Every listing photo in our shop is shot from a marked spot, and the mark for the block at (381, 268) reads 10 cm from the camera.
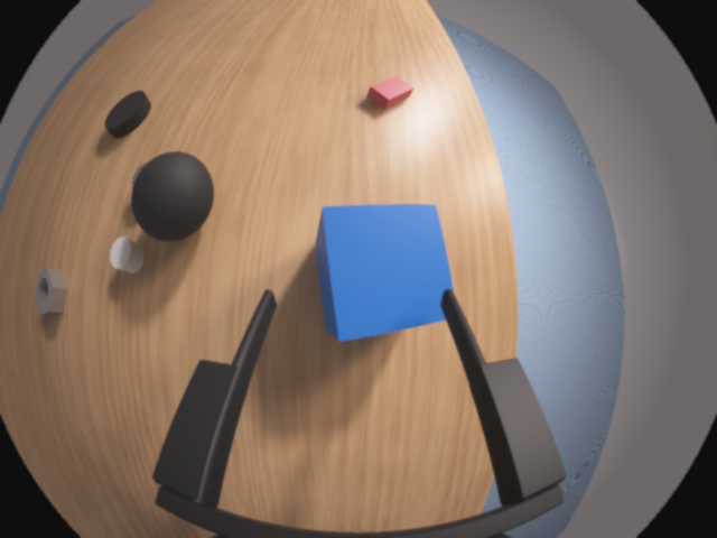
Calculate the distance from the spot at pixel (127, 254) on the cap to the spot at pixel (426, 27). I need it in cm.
52.5
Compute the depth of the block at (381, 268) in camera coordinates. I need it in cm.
10
